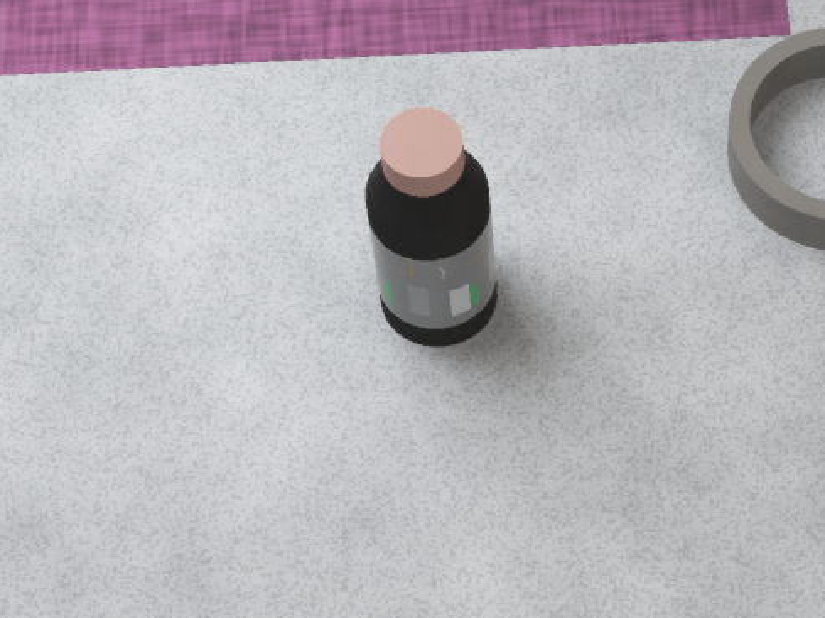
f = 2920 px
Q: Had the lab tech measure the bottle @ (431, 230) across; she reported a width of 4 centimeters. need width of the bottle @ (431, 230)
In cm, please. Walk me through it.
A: Real span ≈ 4.0 cm (given)
Answer: 4.0 cm
